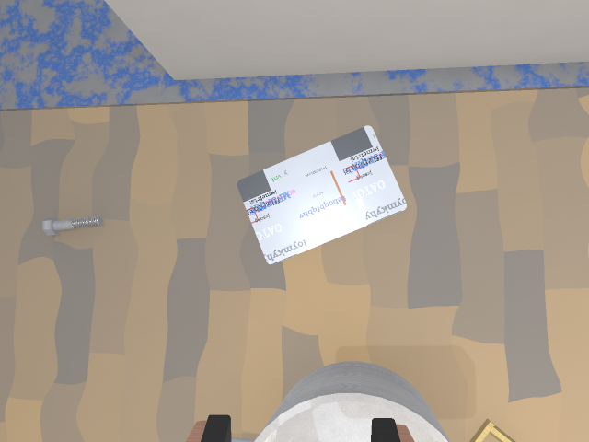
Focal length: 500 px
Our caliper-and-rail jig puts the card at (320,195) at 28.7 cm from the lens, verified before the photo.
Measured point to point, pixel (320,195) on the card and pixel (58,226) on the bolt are 15.8 cm apart.
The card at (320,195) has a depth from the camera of 28.7 cm.
